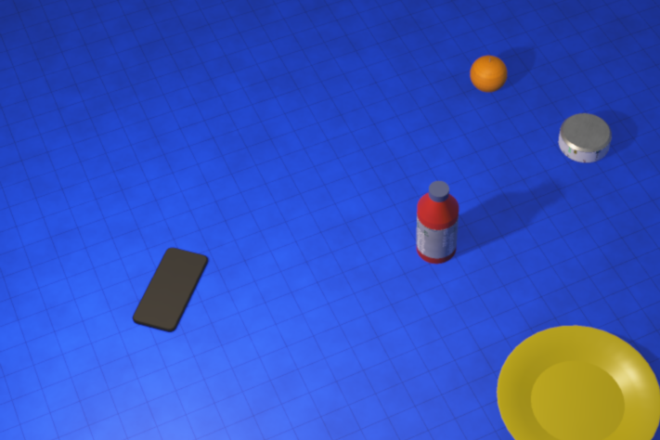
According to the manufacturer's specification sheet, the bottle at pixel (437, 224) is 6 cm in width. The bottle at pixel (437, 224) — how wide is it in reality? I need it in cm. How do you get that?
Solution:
True size ≈ 6.0 cm (given)
No estimate is needed, so the answer is 6.0 cm.
